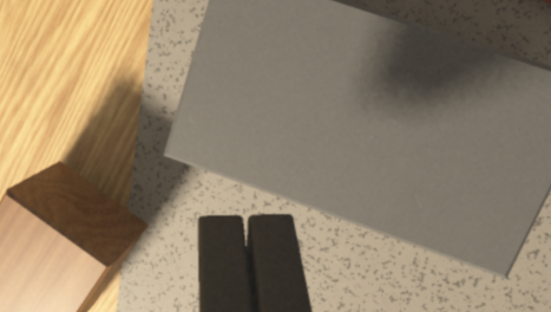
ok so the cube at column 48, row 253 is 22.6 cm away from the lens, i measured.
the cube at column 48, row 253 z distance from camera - 22.6 cm
